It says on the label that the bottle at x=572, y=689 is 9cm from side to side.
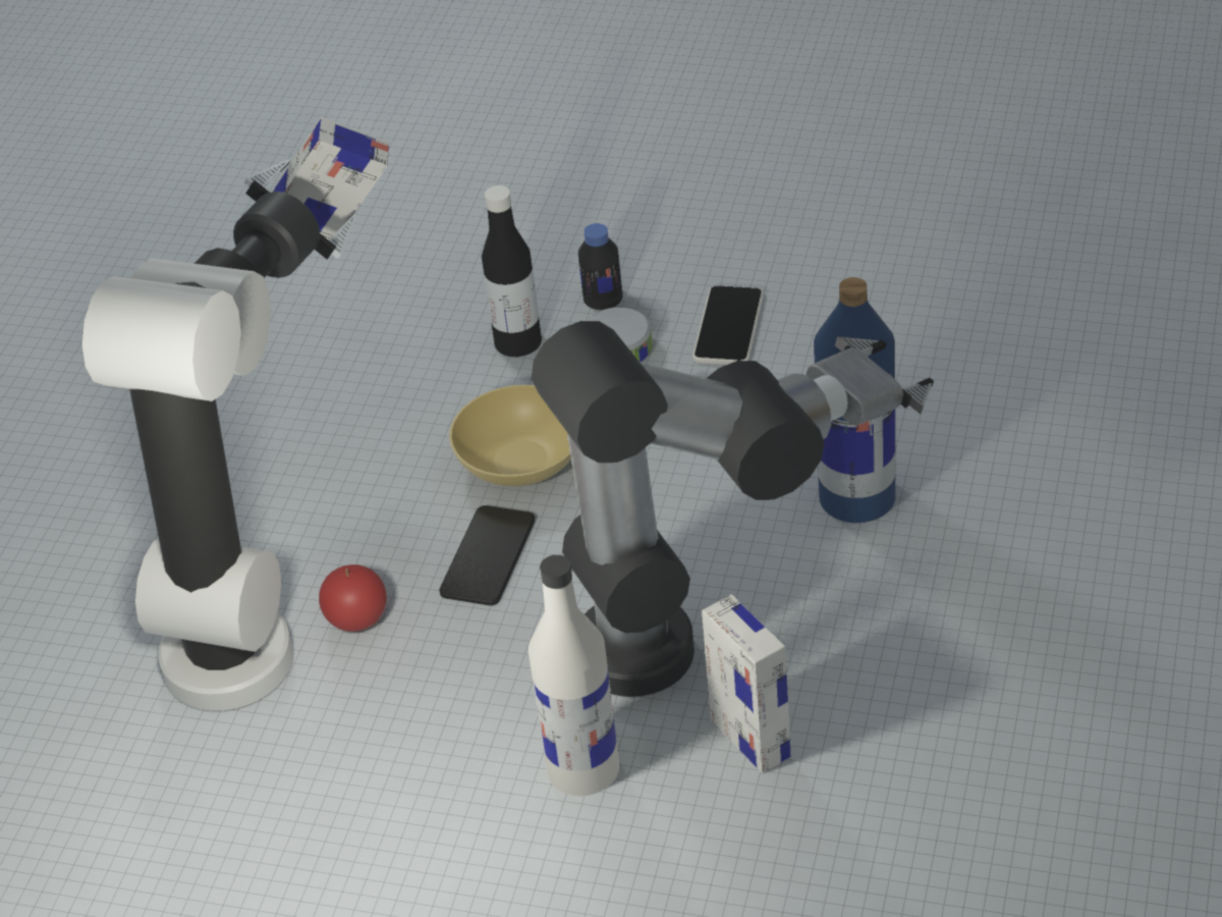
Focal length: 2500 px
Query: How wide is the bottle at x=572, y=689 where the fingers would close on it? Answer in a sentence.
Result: That's given as 9cm.
